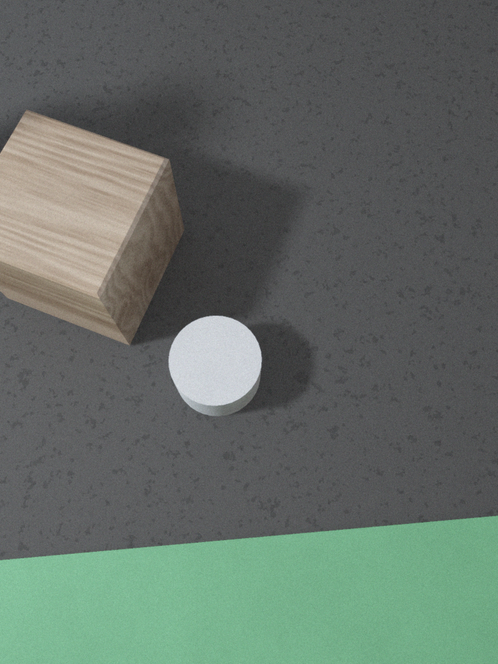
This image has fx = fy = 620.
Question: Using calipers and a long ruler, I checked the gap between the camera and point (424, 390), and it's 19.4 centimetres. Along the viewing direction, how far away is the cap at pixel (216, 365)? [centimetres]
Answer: 17.8

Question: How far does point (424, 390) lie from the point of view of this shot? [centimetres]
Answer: 19.4

